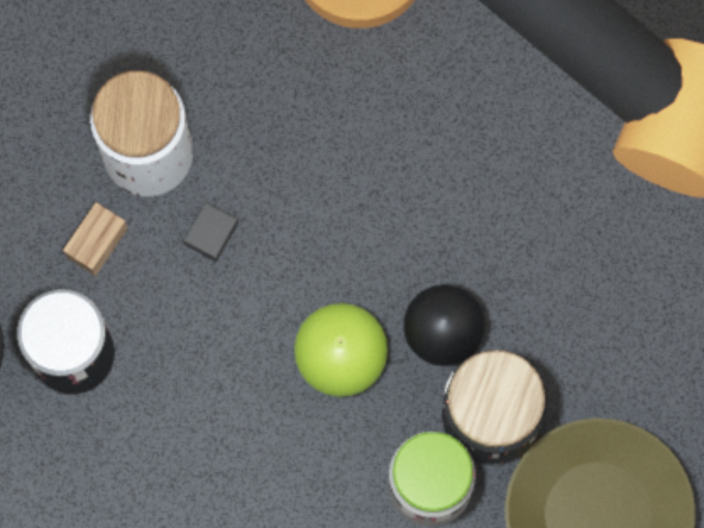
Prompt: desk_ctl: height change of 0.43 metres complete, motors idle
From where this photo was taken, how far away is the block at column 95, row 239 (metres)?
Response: 2.59

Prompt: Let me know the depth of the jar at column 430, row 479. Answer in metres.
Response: 2.48

